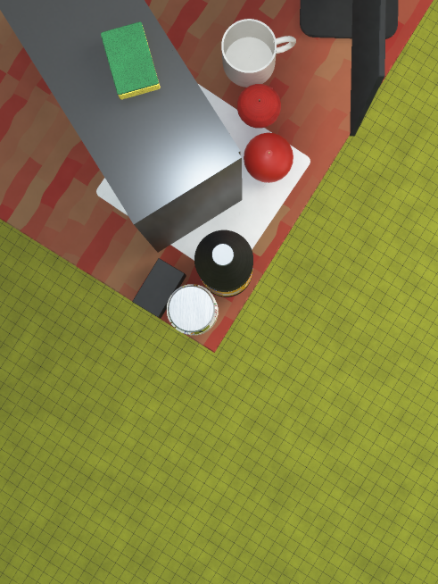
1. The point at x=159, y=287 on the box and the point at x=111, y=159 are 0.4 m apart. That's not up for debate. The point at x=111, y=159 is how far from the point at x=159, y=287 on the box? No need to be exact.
0.4 m
